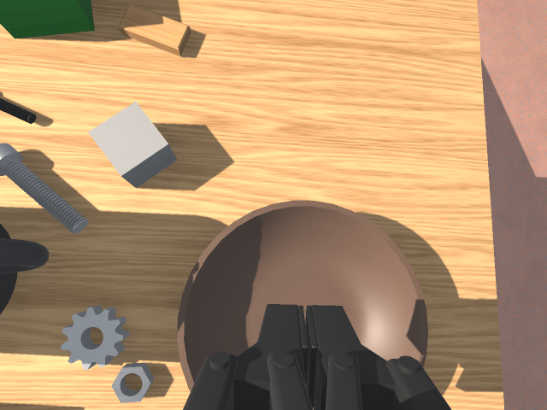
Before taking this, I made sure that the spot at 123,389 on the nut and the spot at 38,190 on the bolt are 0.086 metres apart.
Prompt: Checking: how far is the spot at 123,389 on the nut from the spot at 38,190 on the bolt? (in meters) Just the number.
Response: 0.086

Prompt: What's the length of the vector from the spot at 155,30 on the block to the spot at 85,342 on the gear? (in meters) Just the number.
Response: 0.137

